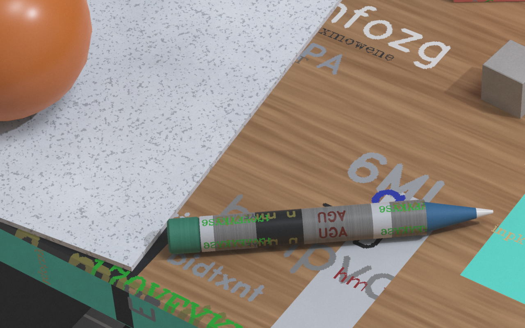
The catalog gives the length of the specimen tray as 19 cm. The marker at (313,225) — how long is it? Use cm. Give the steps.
Depth ≈ 79.0 cm
Opposite edges: (167, 236), (492, 211)
Apparent size = √((492 − 167)² + (236 − 211)²) = 326 px
Focal length ≈ 1880 px
Real size = depth × apparent size ÷ focal length = 79.0 × 326 ÷ 1880 = 13.7 cm
